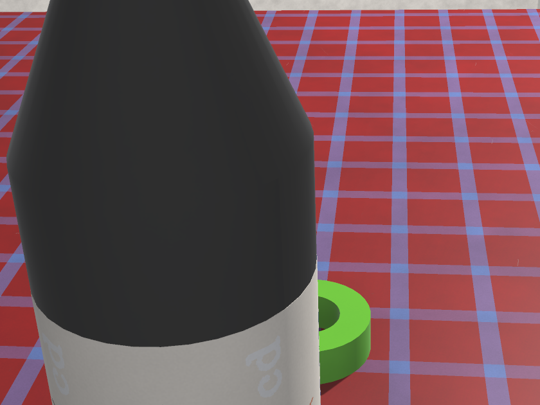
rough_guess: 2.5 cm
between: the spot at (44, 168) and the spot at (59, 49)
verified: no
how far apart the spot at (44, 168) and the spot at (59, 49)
2.6 cm.
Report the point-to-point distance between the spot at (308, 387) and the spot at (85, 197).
8.6 cm.
